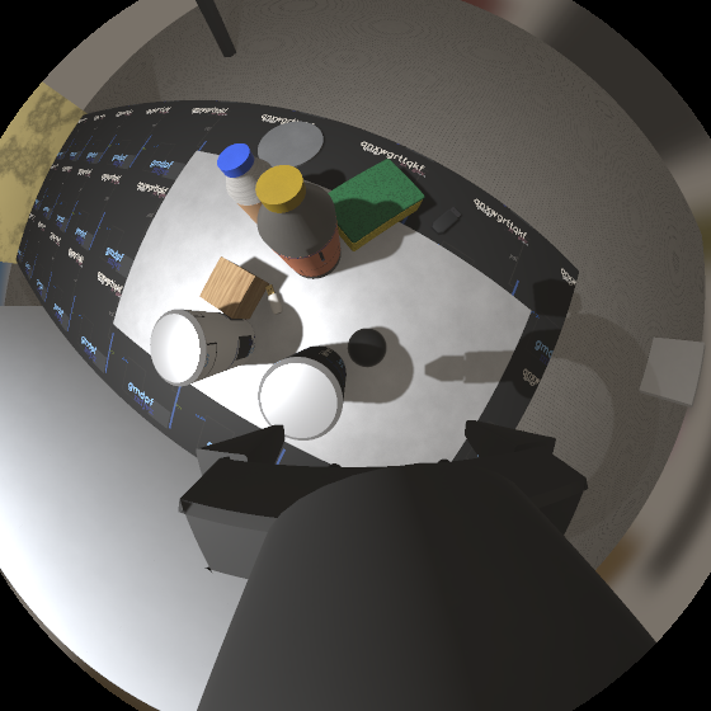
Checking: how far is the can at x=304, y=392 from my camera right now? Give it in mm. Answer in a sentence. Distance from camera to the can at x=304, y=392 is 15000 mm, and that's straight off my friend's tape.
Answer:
It looks closer to 184 mm, so I'd double-check that 15000 mm.
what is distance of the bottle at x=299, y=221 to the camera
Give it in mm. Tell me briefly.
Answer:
Roughly 156 mm from the viewpoint.
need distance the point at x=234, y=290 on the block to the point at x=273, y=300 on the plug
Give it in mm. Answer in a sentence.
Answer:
That's roughly 51 mm.
